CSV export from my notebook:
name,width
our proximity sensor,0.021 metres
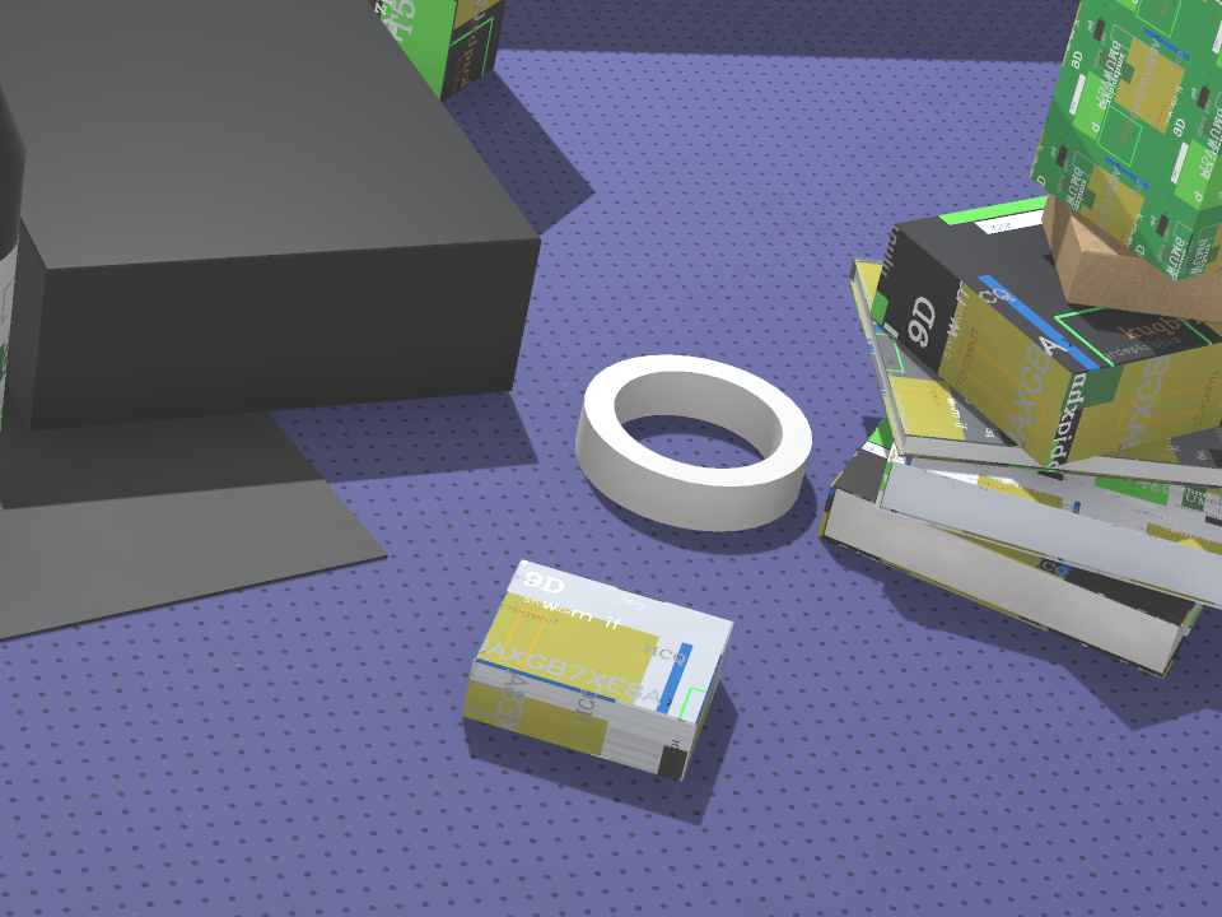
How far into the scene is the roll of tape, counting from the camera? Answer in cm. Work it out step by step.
Physical size ≈ 10.0 cm
Edges: (581, 415), (803, 470)
Size in pixels = sqrt((803 - 581)^2 + (470 - 415)^2) = 229 px
Focal length ≈ 3230 px
Depth = focal length * physical size / size in pixels = 3230 * 10.0 / 229 = 141.0 cm
